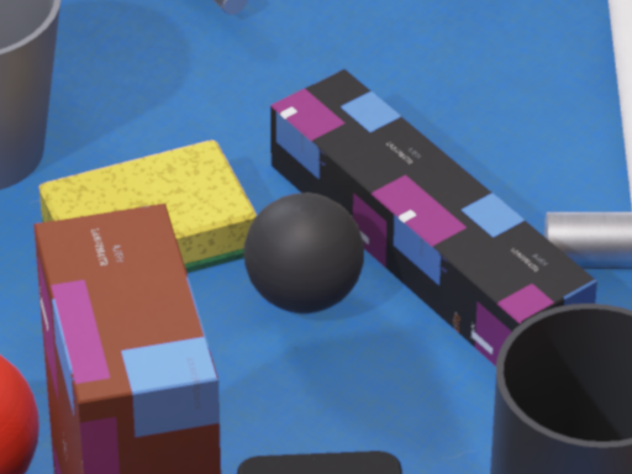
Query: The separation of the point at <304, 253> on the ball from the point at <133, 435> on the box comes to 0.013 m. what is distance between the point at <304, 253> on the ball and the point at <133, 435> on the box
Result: I think there's been a mix-up: it looks like 0.23 m, not 0.013 m.
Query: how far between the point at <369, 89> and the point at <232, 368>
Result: 0.21 m
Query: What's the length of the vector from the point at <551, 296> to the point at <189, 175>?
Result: 0.19 m
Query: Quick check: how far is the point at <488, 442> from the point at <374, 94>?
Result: 0.2 m
